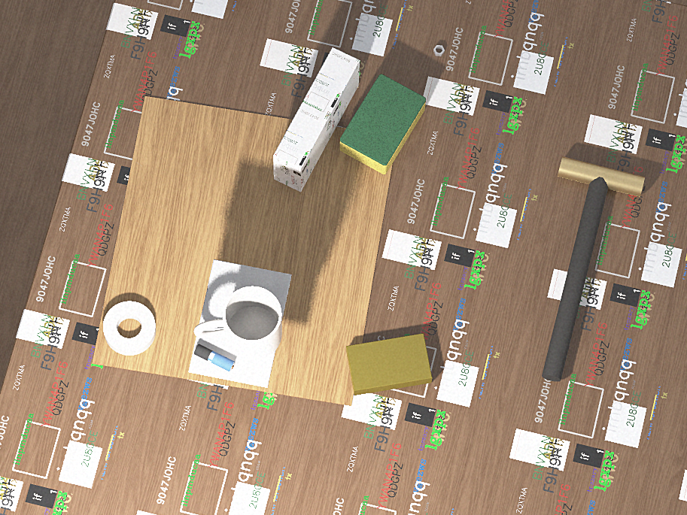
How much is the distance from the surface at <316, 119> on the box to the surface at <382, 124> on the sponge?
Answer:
About 0.3 ft.
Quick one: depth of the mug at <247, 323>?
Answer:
It's about 11.7 ft away.
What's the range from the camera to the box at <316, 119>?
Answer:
Around 12.2 ft.
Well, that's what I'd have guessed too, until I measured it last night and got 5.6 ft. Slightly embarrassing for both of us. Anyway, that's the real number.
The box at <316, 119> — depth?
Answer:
I'll go with the given 5.6 ft.
